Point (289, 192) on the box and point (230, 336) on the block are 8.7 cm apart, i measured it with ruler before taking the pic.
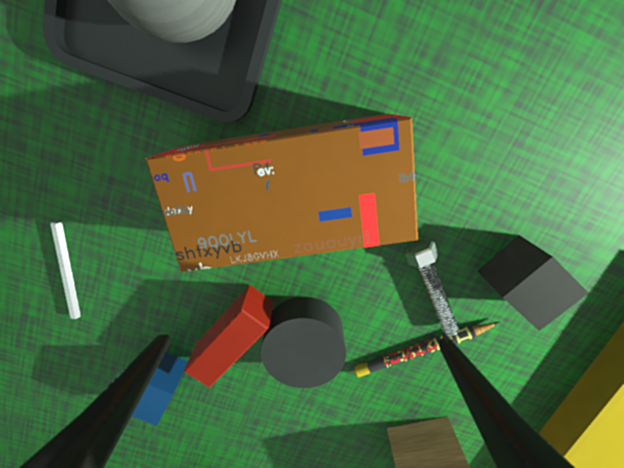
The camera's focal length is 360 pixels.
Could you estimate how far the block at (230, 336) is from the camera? 17.9 cm.
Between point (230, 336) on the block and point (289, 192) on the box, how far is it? 8.7 cm.
